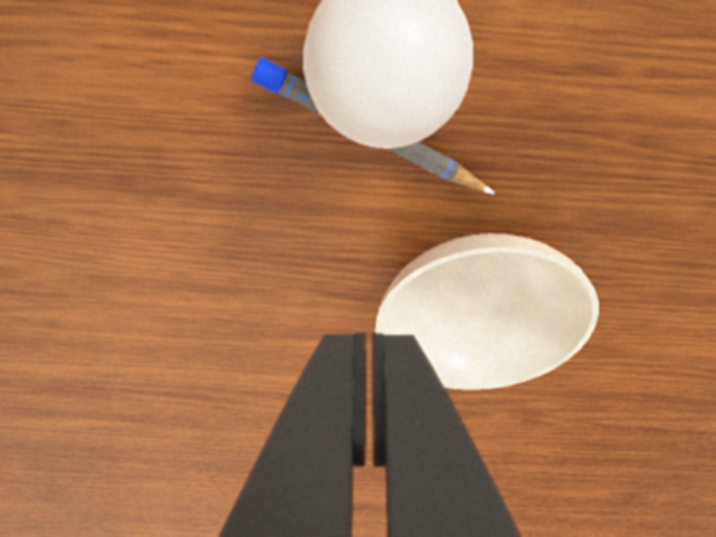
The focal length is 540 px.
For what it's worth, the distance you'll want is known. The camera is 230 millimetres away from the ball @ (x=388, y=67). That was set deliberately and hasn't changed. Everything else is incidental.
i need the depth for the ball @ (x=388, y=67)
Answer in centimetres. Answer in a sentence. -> That's 23 centimetres.
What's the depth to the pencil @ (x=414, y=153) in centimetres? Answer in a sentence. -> It's 33.6 centimetres away.
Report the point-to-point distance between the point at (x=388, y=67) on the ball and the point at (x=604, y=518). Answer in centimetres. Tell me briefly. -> Straight line: 76 centimetres.
